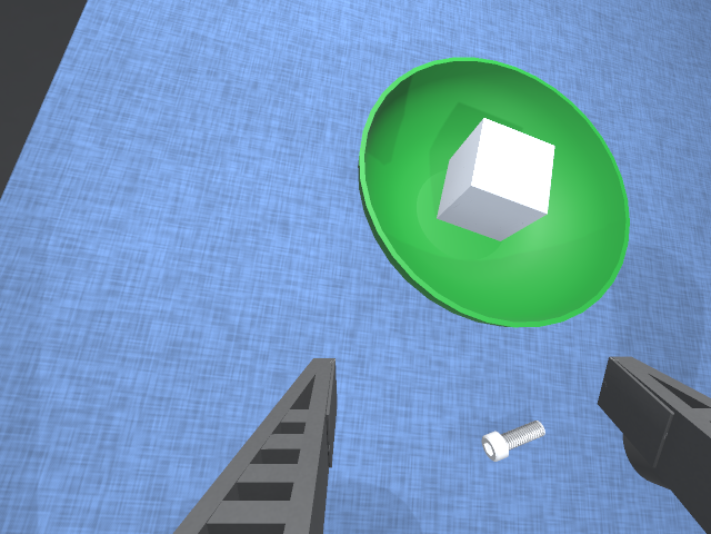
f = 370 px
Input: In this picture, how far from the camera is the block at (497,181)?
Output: approximately 22.5 cm
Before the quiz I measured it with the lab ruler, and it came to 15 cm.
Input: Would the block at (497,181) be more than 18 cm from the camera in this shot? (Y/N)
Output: N
